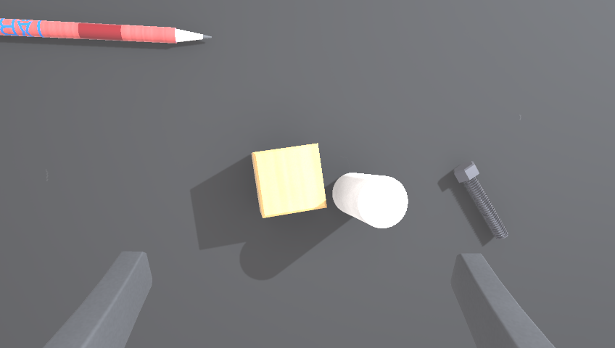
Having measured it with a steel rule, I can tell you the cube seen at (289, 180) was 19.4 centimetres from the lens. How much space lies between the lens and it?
19.4 centimetres.
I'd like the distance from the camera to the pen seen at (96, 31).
About 20.1 centimetres.
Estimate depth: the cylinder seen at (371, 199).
About 18 centimetres.
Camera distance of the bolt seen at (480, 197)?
About 23.6 centimetres.
